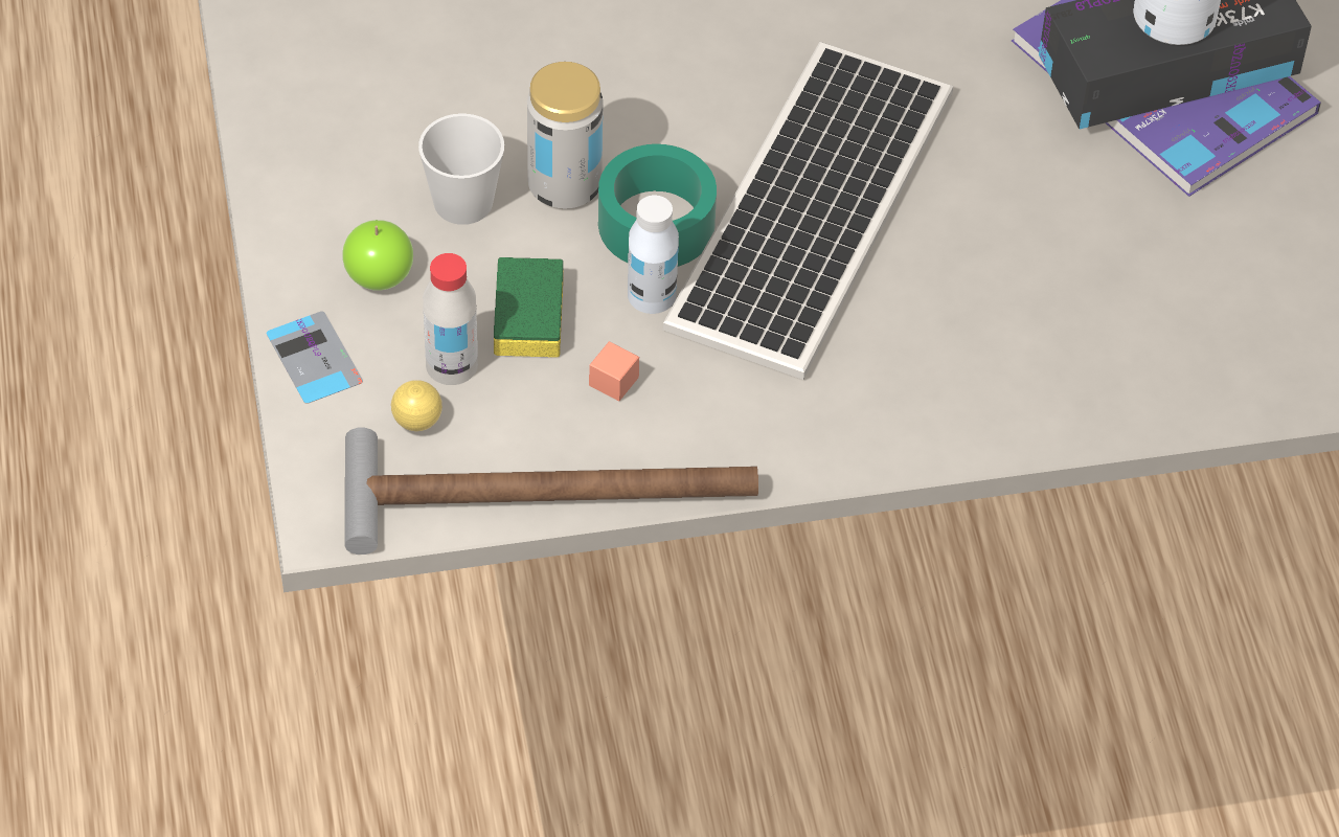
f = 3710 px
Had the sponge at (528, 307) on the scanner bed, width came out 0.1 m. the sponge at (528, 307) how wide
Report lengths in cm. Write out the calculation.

Real span = 10.0 cm (as stated)
Answer: 10.0 cm
